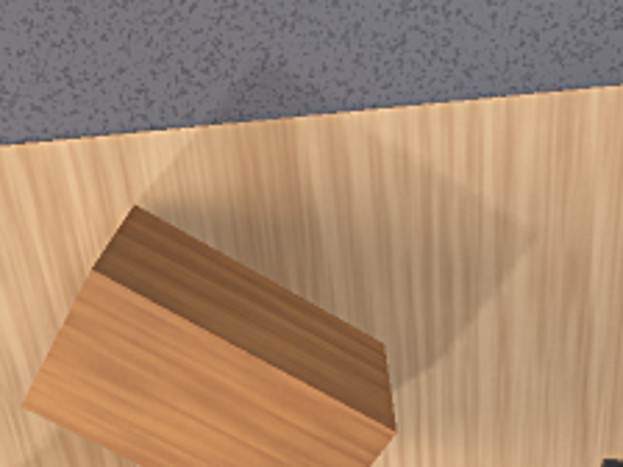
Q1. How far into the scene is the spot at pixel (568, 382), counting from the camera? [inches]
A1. 10.9

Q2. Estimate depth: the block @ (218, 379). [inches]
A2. 8.5

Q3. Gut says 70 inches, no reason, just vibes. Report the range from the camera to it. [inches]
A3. 8.5

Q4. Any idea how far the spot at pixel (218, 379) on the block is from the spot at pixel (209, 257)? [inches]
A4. 1.9

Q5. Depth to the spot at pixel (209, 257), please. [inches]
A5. 10

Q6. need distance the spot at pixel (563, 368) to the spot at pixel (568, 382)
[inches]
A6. 0.2

